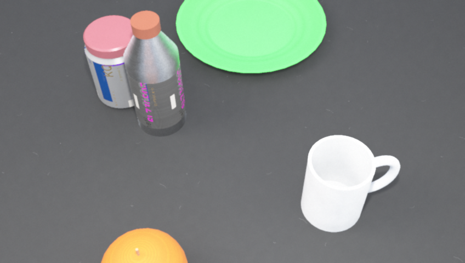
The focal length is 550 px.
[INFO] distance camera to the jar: 627 mm
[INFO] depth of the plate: 776 mm
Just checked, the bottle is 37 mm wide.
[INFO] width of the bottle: 37 mm
